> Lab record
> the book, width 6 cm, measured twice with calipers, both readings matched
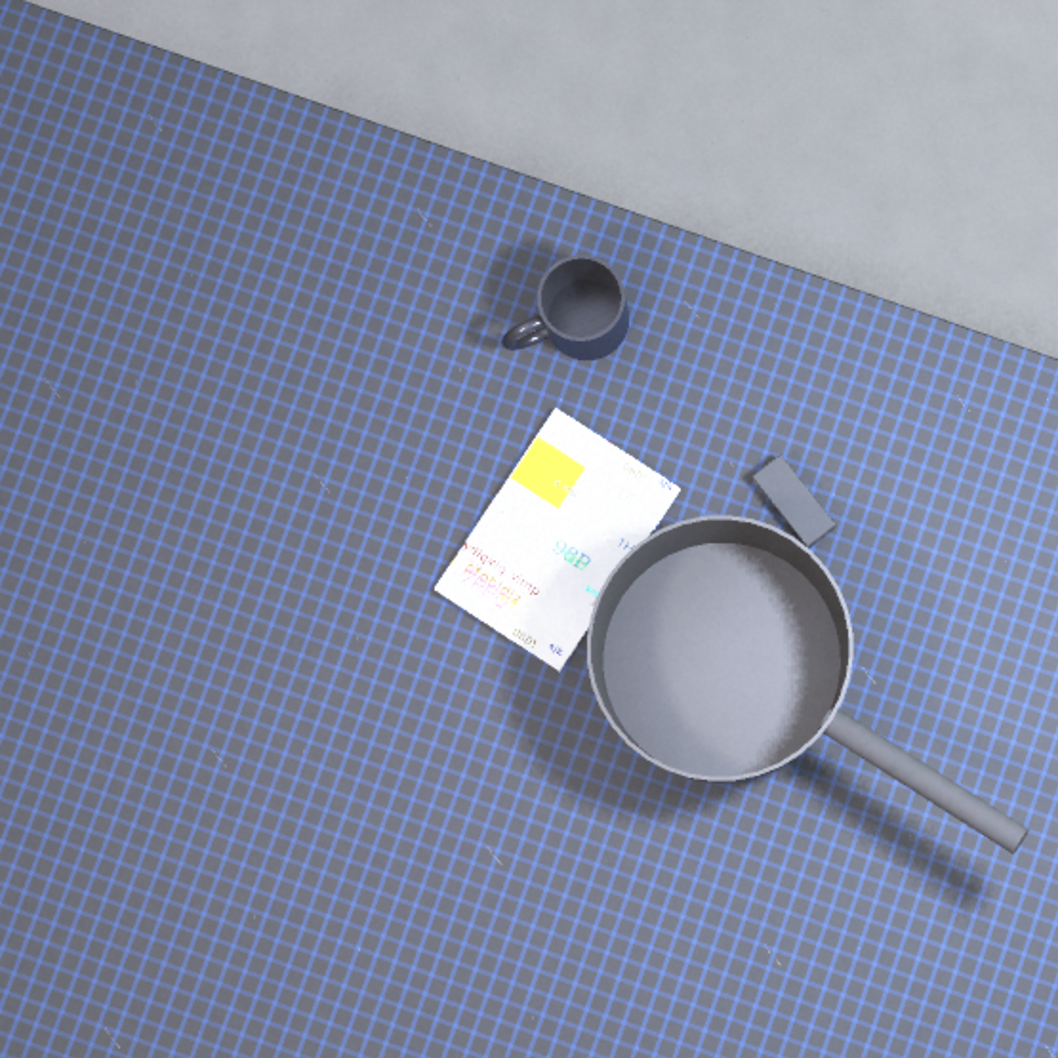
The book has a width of 6 cm.
